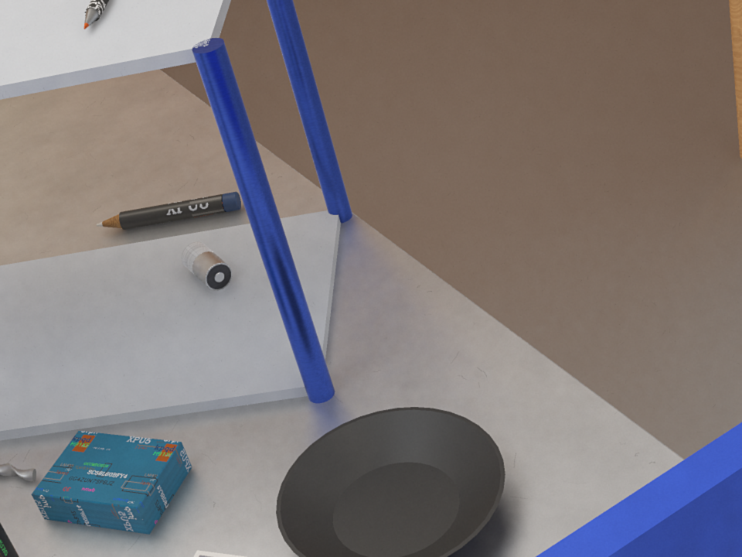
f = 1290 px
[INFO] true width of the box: 9.7 cm
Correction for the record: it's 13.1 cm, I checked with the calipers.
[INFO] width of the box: 13.1 cm
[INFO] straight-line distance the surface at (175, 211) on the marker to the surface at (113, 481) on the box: 51.7 cm
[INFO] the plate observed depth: 119.4 cm
